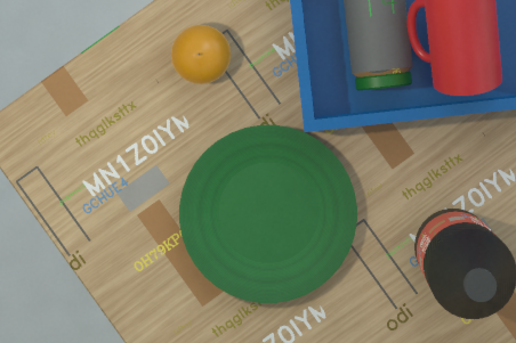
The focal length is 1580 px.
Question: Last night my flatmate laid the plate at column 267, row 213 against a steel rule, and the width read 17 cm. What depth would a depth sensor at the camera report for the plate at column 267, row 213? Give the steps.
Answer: Actual size ≈ 17.0 cm (your figure)
Edges: (179, 214), (356, 214)
Apparent size = 356 - 179 = 177 px
Distance = focal length · actual size / apparent size = 1580 · 17.0 / 177 = 151.8 cm
